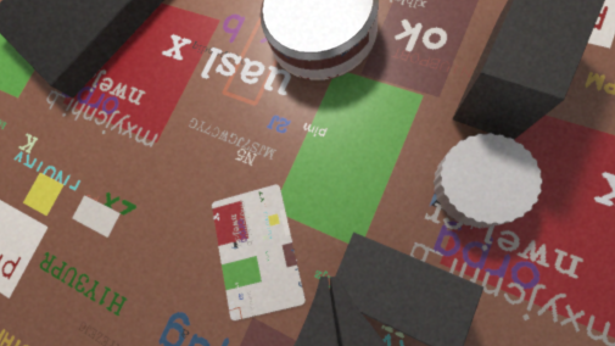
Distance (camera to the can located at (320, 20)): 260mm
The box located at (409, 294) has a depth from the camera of 182mm.
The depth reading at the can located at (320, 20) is 260mm.
